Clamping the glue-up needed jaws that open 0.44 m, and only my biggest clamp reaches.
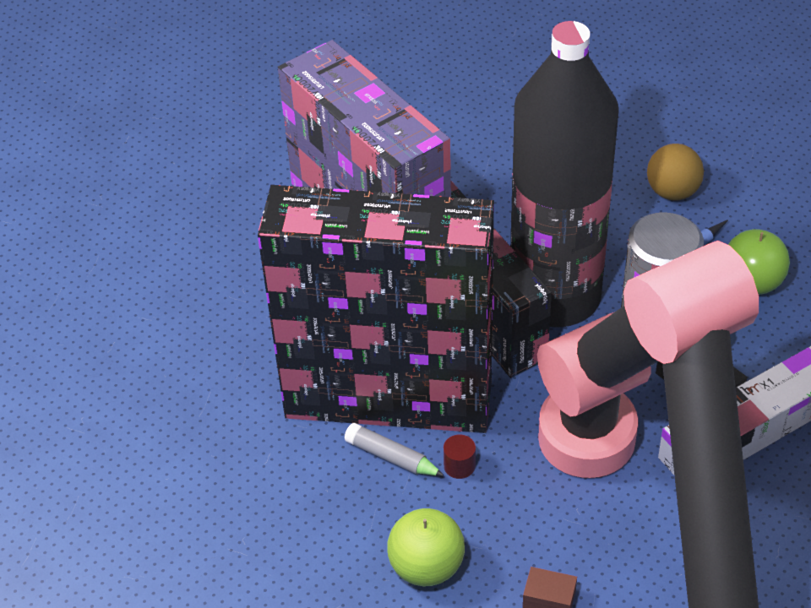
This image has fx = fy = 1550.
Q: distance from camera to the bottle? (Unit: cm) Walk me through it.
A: Physical size ≈ 8.5 cm
Endpoints: (512, 169), (612, 178)
Apparent size = sqrt((612 - 512)^2 + (178 - 169)^2) = 100 px
Distance = focal length * physical size / apparent size = 1550 * 8.5 / 100 = 131.8 cm
